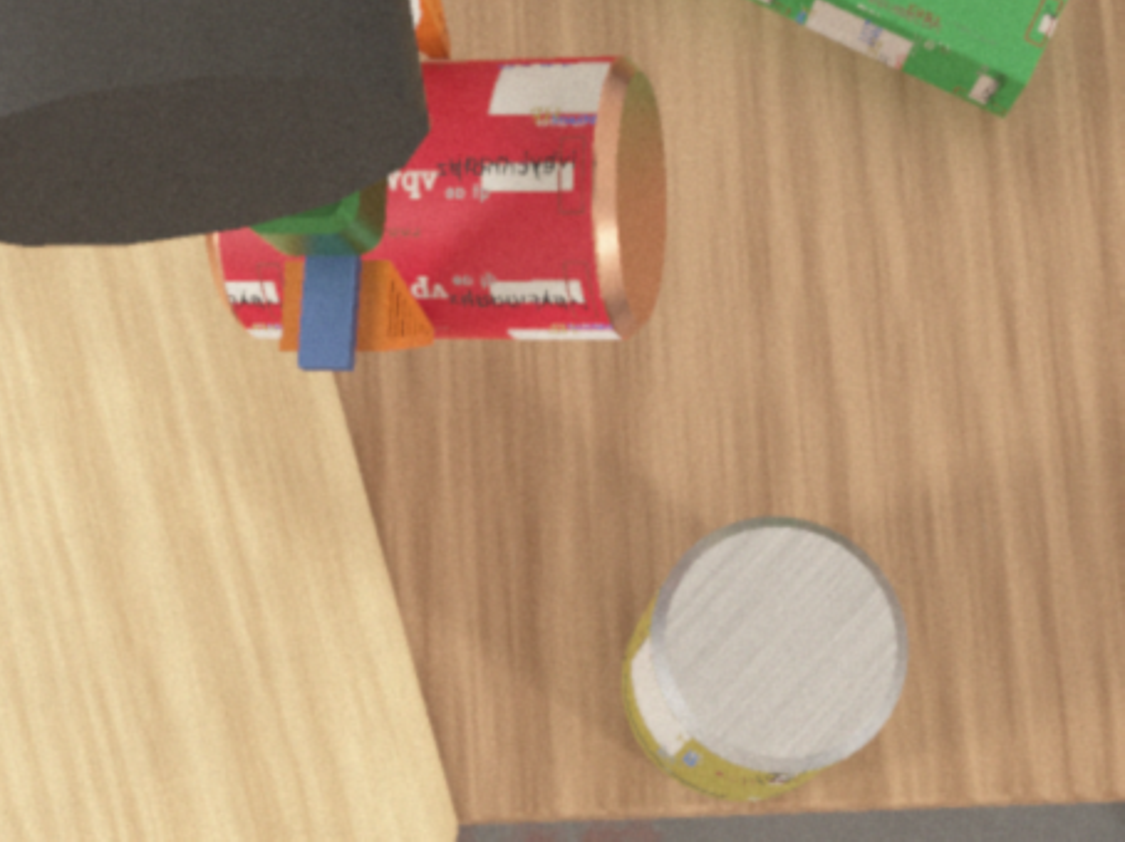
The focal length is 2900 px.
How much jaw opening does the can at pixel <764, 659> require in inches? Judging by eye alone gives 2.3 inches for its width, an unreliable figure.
2.8 inches

